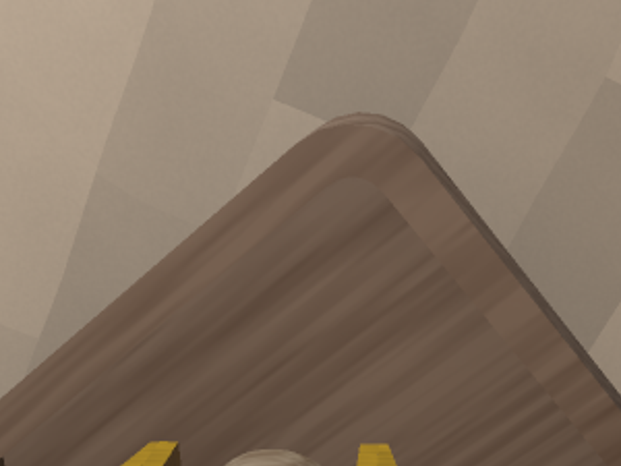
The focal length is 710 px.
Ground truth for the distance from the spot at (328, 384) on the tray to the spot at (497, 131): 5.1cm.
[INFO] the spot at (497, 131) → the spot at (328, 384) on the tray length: 5.1cm
